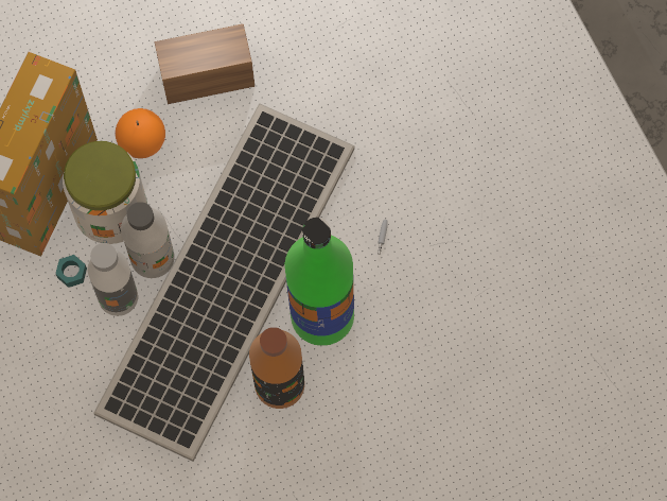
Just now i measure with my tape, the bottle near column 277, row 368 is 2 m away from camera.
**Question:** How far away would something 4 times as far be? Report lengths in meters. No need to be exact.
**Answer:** 8

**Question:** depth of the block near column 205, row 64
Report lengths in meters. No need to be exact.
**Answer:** 2.2

